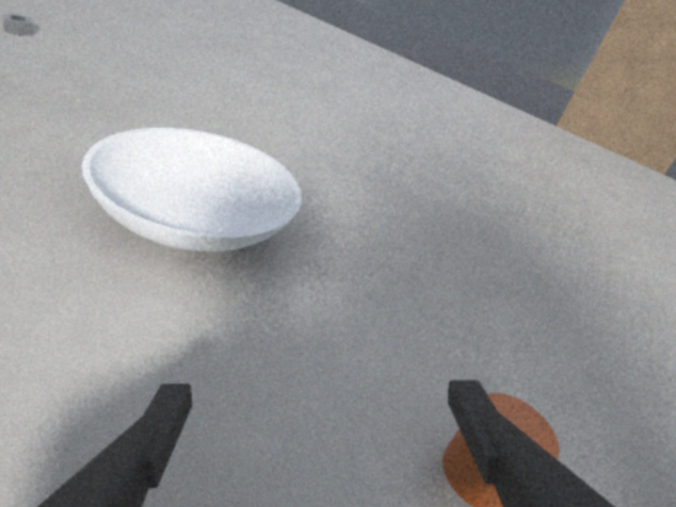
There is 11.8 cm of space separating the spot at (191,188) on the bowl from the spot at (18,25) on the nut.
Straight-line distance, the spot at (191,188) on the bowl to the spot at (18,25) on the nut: 11.8 cm.
